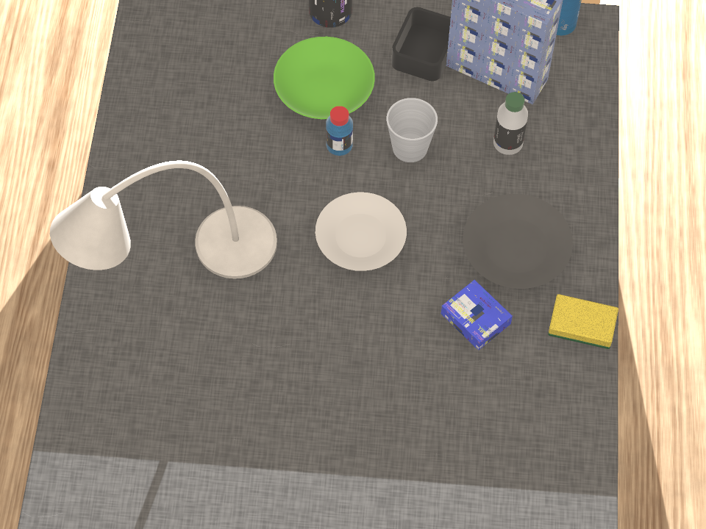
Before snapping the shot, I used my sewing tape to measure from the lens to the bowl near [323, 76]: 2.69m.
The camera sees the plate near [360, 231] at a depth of 2.55m.
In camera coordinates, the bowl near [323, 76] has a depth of 2.69m.
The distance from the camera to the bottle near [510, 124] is 2.55m.
